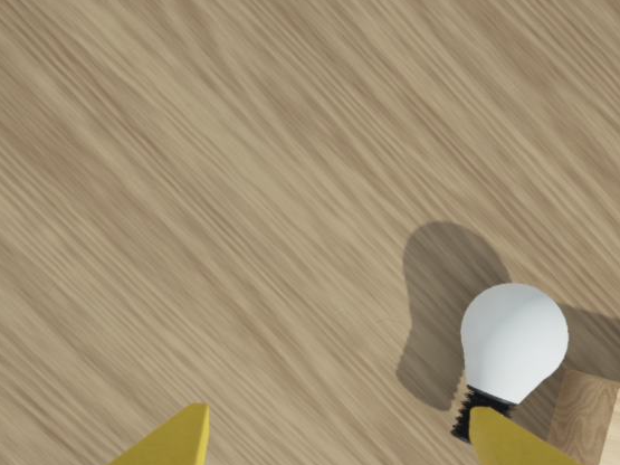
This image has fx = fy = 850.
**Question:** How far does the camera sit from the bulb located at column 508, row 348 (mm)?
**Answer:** Approx. 263 mm.

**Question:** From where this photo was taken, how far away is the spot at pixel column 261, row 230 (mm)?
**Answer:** Approx. 278 mm.

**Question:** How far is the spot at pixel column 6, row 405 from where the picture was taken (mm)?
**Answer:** Approx. 263 mm.

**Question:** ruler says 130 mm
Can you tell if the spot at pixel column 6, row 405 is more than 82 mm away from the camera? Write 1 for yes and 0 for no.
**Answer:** 1

